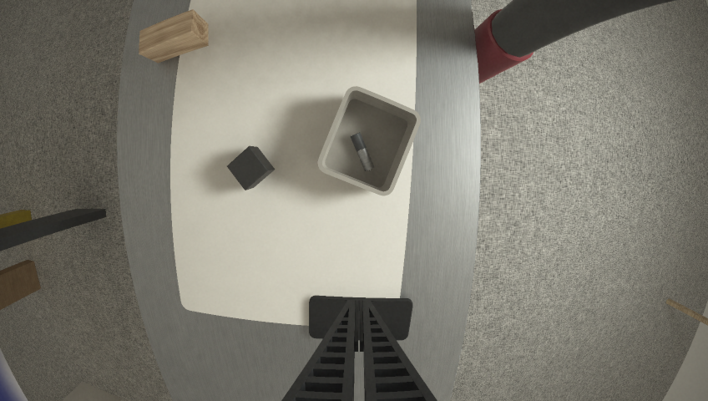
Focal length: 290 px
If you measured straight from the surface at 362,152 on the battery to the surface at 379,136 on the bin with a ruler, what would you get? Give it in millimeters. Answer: approx 35 mm
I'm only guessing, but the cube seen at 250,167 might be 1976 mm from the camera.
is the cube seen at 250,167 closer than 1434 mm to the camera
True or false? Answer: True.
